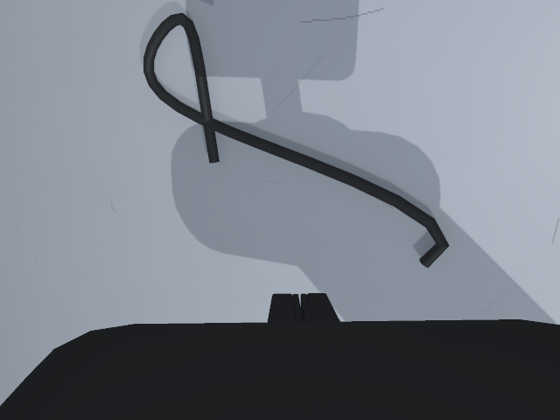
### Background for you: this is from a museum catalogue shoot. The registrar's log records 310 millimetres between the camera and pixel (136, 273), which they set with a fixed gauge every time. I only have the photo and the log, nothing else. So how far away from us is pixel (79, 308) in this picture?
Approx. 348 millimetres

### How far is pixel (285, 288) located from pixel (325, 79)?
Approx. 123 millimetres

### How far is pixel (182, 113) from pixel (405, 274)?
Approx. 153 millimetres

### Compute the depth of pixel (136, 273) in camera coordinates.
310 millimetres

